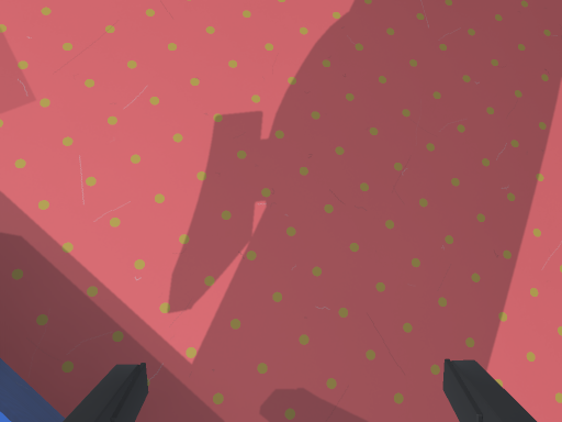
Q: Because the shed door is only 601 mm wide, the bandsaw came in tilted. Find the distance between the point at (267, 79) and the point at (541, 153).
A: 113 mm
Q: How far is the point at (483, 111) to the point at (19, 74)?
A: 173 mm
